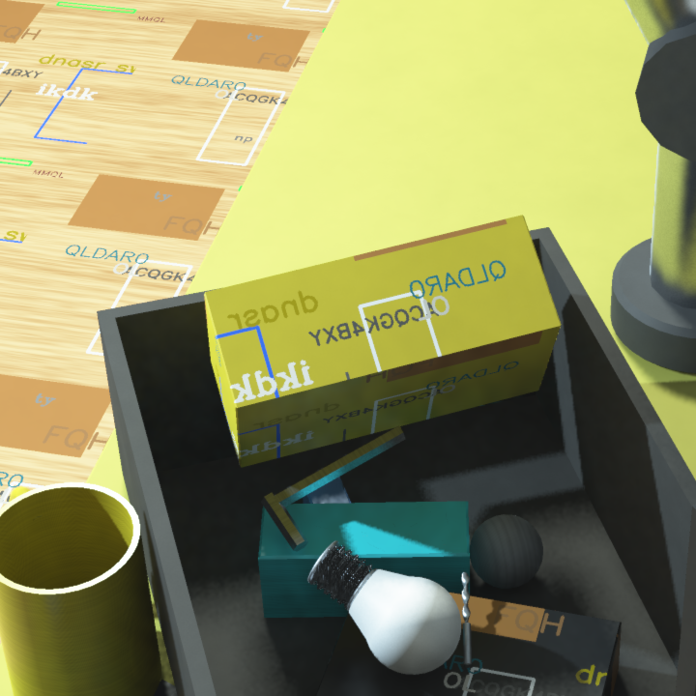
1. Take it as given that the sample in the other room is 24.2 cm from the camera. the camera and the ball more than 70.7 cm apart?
Yes.
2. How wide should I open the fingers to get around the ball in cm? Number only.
3.9
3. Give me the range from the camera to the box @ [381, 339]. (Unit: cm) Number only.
97.7
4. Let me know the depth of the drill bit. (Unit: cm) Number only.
98.9
